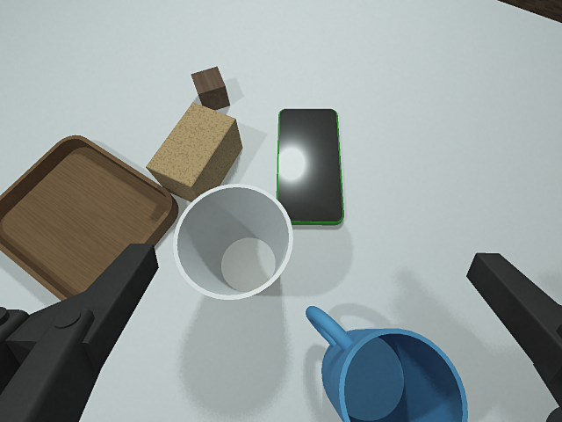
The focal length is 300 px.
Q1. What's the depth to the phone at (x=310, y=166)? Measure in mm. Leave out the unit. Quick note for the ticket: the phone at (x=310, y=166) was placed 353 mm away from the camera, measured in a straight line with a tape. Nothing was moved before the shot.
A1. 353

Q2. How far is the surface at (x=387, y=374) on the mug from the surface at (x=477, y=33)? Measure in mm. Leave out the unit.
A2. 481

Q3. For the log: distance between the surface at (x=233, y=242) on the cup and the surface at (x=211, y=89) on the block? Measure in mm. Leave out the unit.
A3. 189

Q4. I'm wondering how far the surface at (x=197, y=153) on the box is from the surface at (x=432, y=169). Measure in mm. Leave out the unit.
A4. 272

